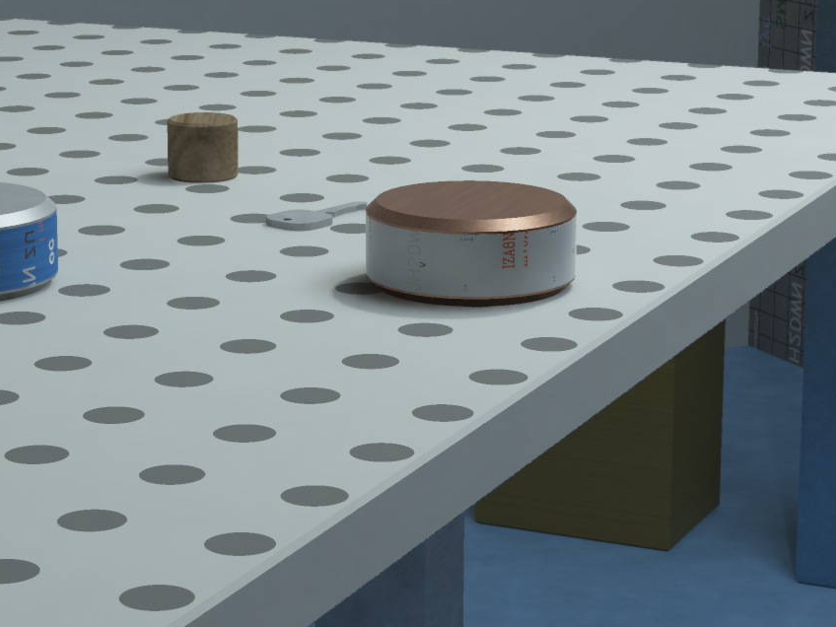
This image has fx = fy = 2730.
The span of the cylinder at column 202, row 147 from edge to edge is 0.033 m.
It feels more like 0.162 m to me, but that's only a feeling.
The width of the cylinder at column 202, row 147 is 0.033 m.
